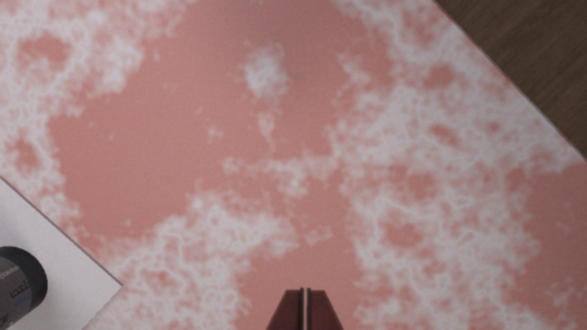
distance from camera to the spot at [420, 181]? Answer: about 9.2 in
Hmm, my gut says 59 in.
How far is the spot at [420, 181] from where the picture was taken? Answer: about 9.2 in
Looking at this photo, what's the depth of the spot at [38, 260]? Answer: about 10.3 in
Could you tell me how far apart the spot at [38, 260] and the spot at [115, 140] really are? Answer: about 4.1 in
